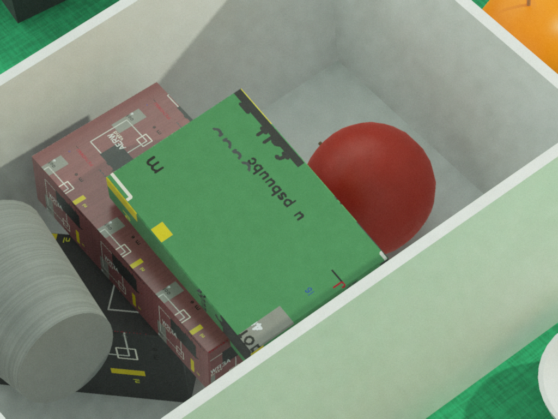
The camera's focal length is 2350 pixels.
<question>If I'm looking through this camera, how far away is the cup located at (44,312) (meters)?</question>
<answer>roughly 1.29 meters</answer>
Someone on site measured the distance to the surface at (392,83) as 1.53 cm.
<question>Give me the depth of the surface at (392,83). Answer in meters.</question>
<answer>I think there's been a mix-up: it looks like 1.53 meters, not 1.53 cm.</answer>
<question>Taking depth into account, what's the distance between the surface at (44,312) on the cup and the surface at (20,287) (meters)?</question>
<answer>roughly 0.02 meters</answer>
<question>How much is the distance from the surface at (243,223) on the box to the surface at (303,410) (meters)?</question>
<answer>roughly 0.11 meters</answer>
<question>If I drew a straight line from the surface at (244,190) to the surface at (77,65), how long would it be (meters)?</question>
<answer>roughly 0.14 meters</answer>
